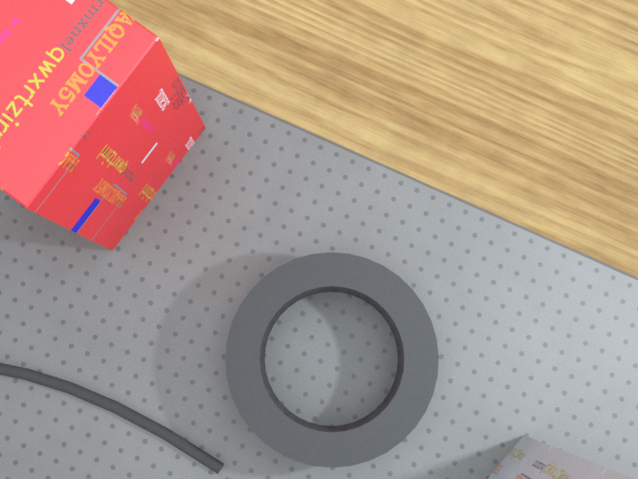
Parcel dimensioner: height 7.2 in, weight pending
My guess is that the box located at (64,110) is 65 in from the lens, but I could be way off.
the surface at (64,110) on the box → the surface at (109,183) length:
3.1 in
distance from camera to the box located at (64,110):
16.5 in
